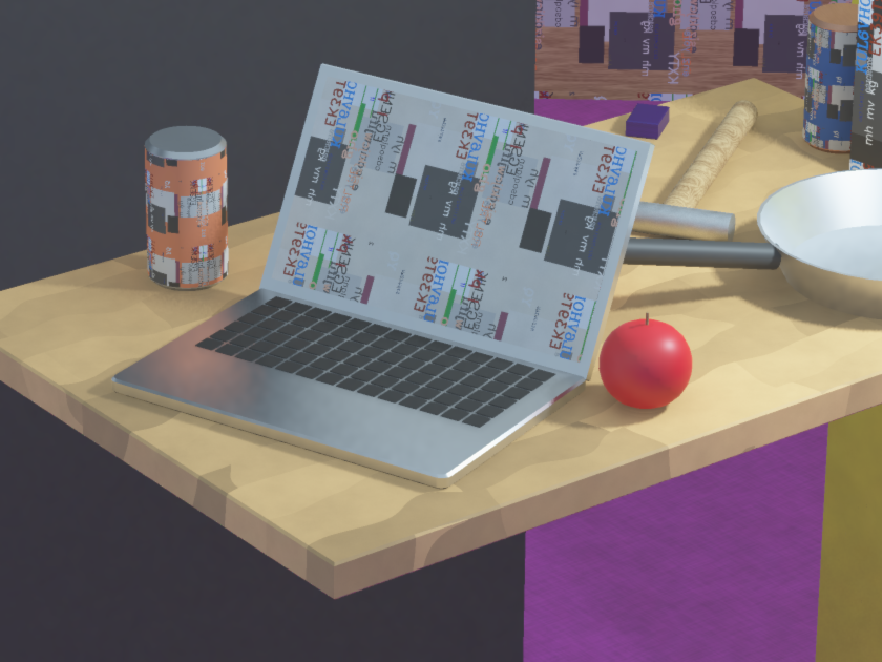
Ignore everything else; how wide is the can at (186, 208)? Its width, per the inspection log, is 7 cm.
7 cm
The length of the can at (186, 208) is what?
about 14 cm
